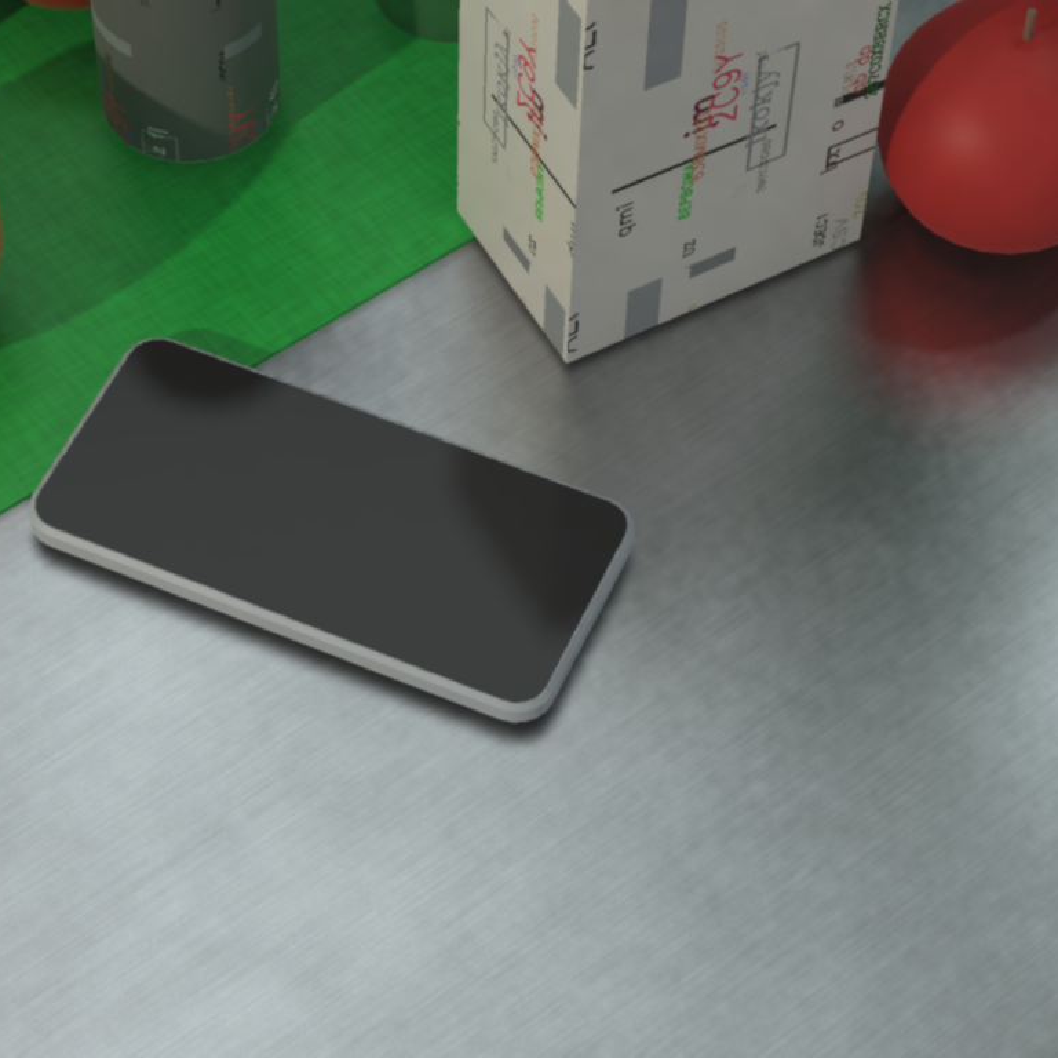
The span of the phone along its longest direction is 15.3 centimetres.
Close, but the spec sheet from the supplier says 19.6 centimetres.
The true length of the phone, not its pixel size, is 19.6 centimetres.
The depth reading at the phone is 114.2 centimetres.
